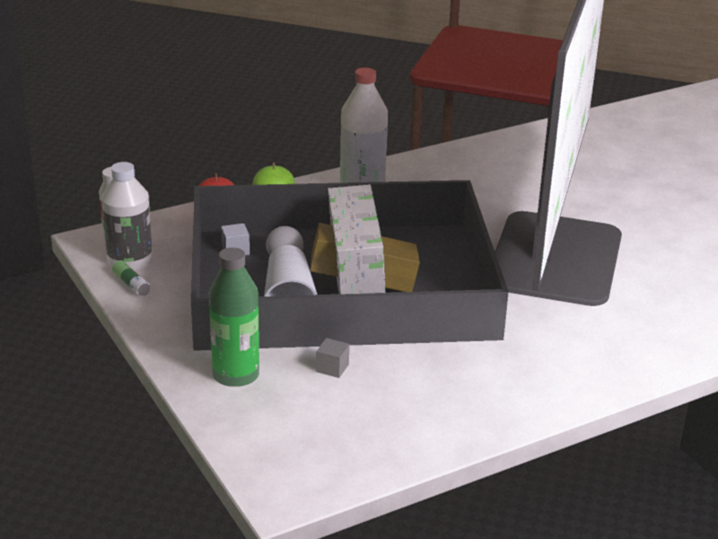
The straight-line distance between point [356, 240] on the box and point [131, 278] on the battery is 1ft.
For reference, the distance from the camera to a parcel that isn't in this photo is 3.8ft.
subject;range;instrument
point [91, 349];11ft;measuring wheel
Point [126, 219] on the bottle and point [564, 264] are 2.1ft apart.
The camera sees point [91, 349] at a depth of 11ft.
